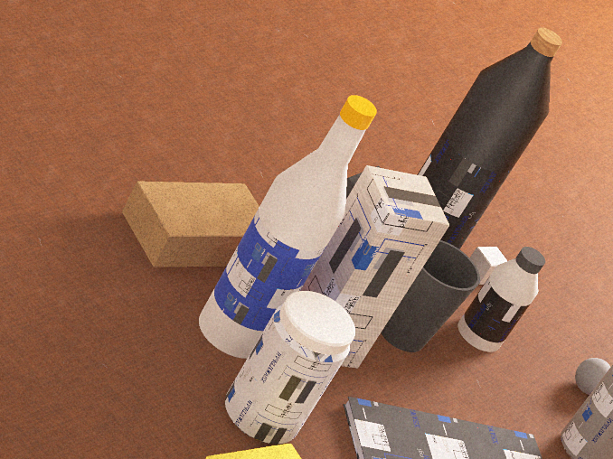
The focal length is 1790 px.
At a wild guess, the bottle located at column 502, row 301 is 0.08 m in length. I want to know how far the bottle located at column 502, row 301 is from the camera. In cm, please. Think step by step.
Actual span ≈ 13.0 cm
Edge pixels: (472, 344), (537, 250)
Span in the image = sqrt((537 - 472)^2 + (344 - 250)^2) = 114 px
Depth = focal length * actual span / span in the image = 1790 * 13.0 / 114 = 204.1 cm
